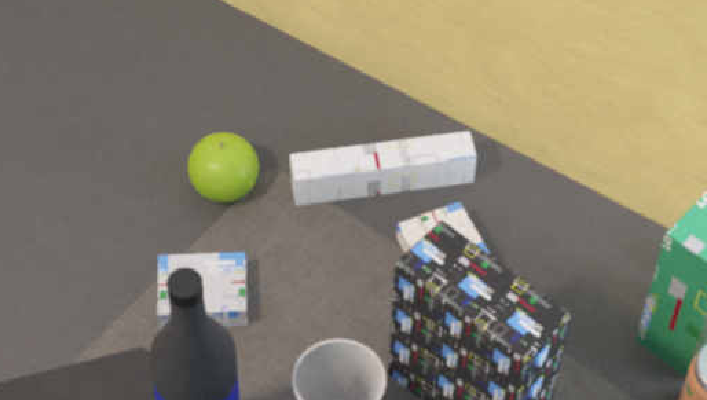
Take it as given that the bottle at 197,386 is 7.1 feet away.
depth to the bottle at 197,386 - 7.1 feet.
